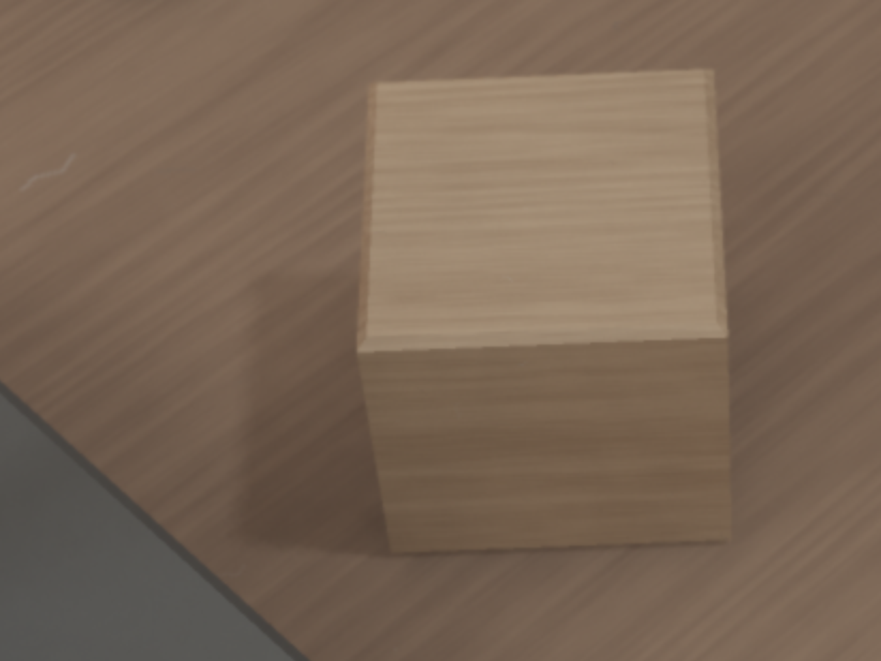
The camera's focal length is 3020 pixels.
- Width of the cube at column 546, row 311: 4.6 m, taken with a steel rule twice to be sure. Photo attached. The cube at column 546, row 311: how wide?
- It looks closer to 4.6 cm, so I'd double-check that 4.6 m.
